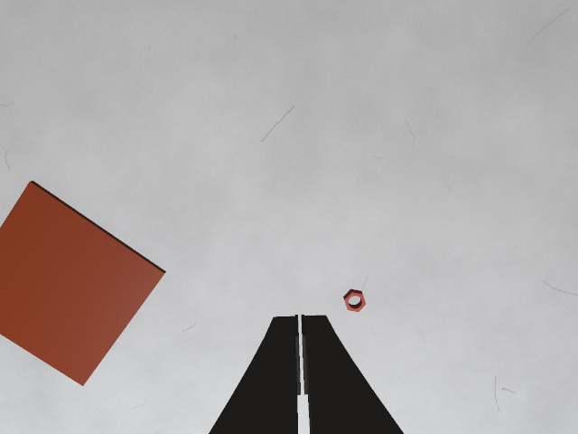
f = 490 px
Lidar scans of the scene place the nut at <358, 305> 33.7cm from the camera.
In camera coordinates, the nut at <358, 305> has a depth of 33.7cm.
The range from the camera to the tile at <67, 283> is 33.3cm.
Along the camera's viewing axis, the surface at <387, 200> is 32.5cm out.
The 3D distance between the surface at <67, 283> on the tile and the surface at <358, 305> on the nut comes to 20cm.
